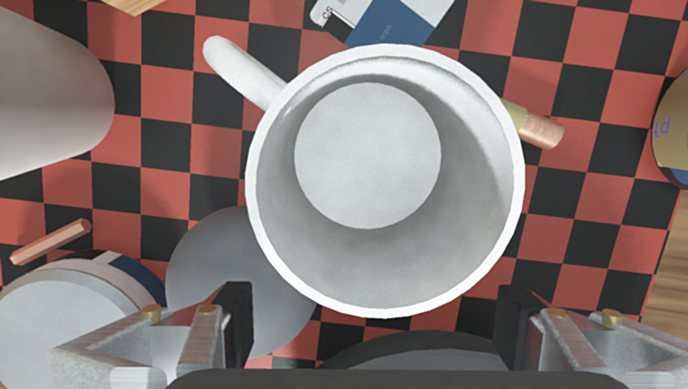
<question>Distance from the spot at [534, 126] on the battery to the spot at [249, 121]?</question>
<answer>Roughly 142 mm</answer>
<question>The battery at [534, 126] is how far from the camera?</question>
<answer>Roughly 176 mm</answer>
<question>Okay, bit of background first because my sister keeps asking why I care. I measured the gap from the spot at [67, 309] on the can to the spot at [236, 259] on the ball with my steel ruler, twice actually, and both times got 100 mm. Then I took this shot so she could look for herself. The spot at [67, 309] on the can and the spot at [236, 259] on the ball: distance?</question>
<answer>100 mm</answer>
